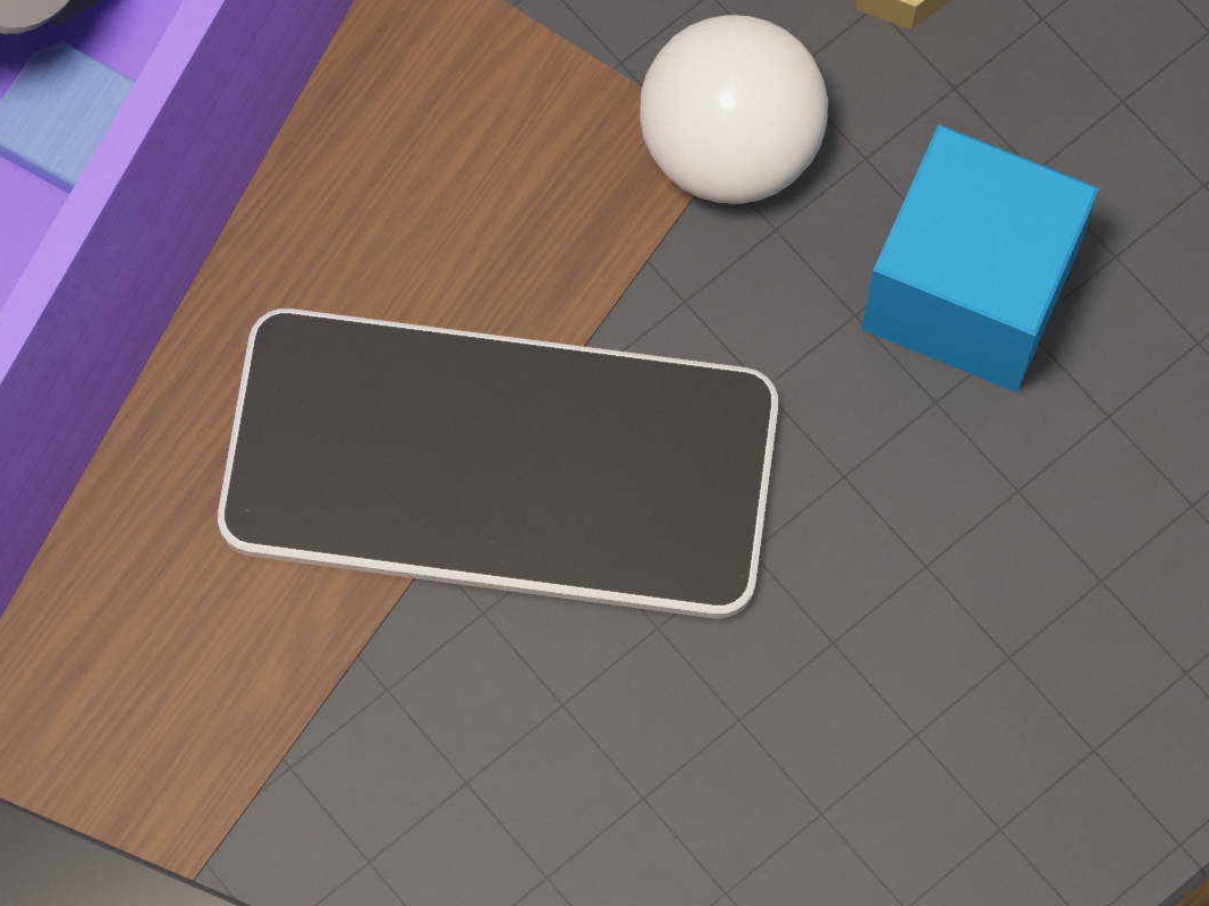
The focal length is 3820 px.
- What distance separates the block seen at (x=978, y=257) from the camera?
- 111.4 cm
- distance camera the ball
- 112.5 cm
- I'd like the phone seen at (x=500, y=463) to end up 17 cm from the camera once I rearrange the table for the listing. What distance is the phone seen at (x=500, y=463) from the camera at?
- 113.9 cm
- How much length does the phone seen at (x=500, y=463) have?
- 16.1 cm
